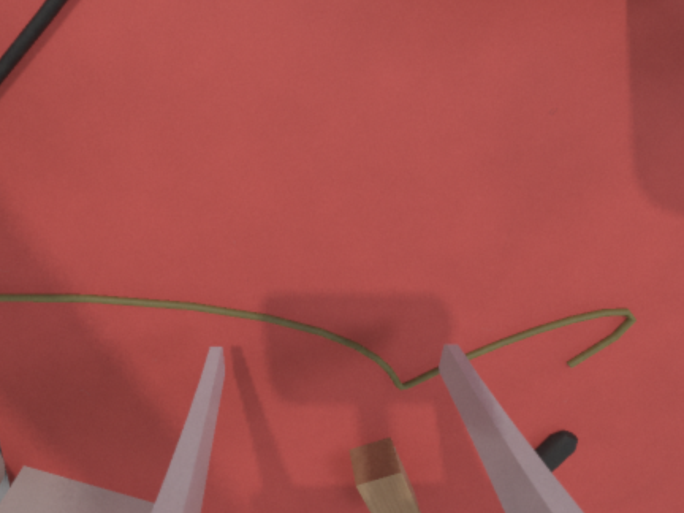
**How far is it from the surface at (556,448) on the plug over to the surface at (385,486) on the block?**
It comes to 3.6 in.

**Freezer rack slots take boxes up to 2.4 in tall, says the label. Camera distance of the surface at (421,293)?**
The surface at (421,293) sits about 6.5 in away.

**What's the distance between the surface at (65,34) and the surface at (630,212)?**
roughly 8.2 in

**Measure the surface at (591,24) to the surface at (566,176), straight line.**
They're about 1.9 in apart.

